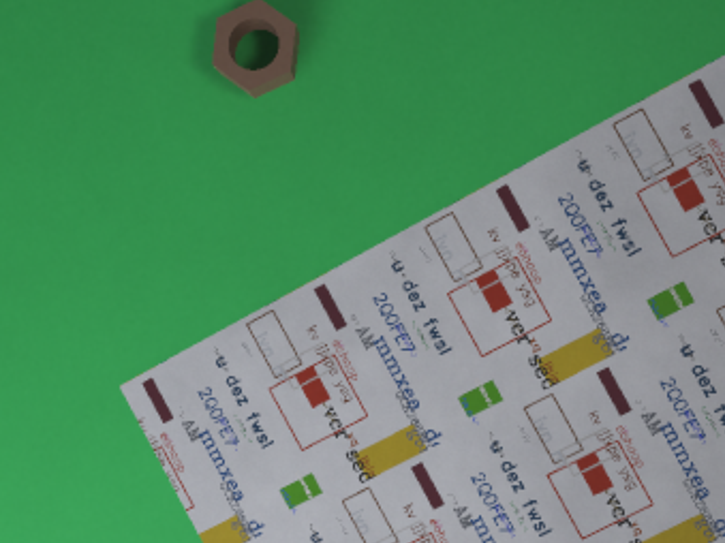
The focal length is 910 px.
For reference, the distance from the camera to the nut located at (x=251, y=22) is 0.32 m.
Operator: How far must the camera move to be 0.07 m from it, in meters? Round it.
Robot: 0.25
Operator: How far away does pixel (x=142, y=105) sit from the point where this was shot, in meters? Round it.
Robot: 0.33
